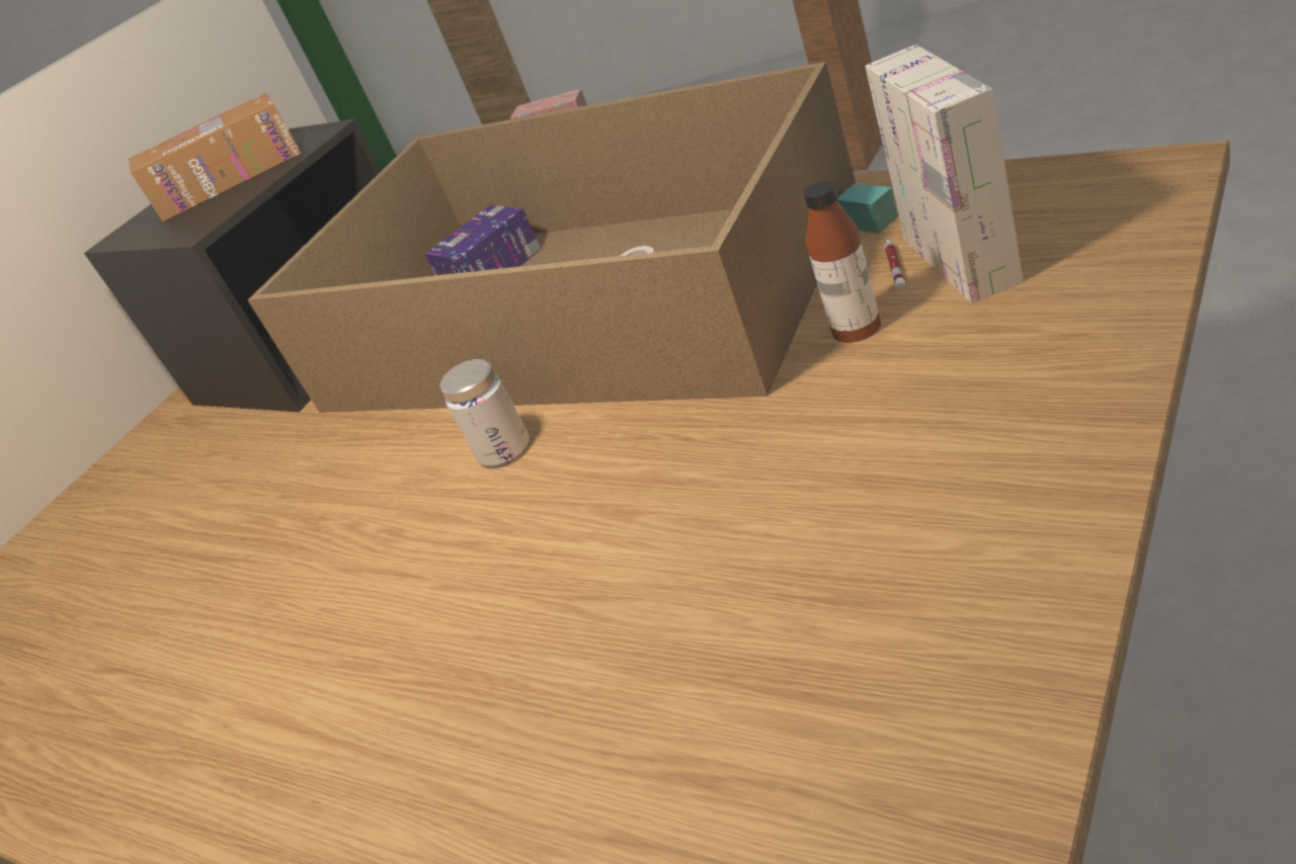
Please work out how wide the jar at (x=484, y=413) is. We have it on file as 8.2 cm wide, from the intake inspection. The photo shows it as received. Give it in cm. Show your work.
Actual size = 8.2 cm (given)
There's nothing to calculate: the width is 8.2 cm.
